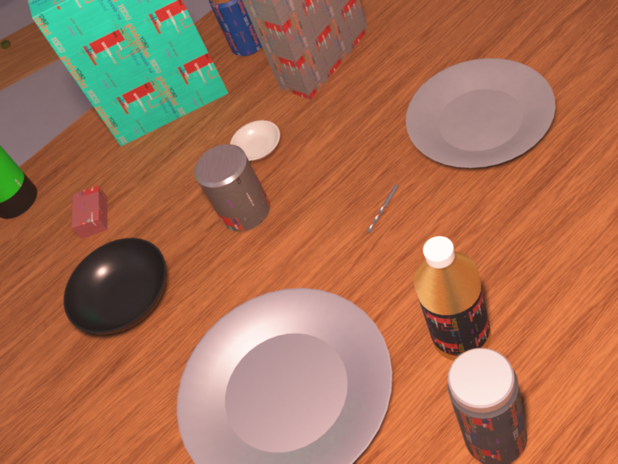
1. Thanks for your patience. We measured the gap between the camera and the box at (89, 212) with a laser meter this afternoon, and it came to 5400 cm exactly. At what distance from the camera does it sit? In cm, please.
Roughly 121 cm. The 5400 cm figure must have the wrong number or unit.
